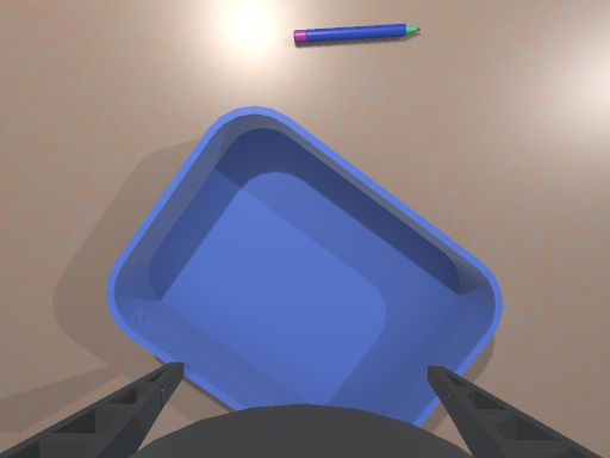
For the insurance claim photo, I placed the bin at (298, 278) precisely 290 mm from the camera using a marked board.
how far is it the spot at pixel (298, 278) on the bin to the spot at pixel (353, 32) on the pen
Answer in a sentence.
I get 172 mm.
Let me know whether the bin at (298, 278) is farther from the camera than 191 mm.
yes
